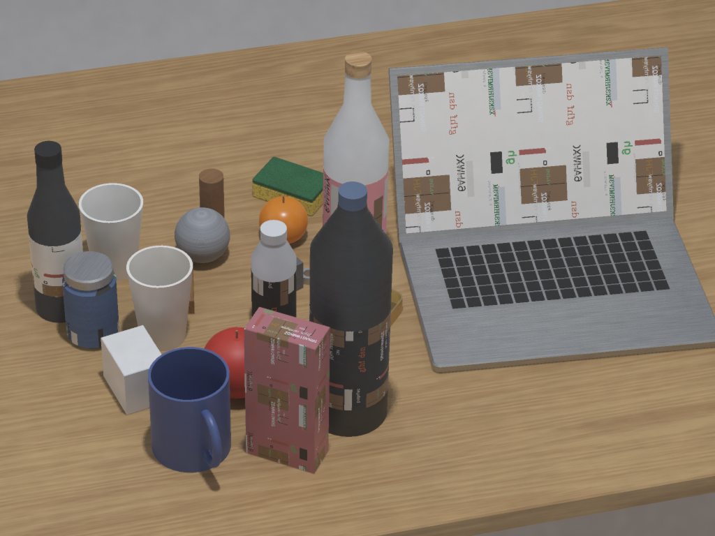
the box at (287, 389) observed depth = 2.4 m.
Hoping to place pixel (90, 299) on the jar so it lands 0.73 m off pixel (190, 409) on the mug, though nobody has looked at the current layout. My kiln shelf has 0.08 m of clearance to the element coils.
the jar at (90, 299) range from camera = 2.56 m.
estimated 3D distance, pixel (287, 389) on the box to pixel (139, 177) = 0.56 m.
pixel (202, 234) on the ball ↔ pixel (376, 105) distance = 0.41 m.
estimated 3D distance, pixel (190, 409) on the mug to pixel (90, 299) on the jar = 0.23 m.
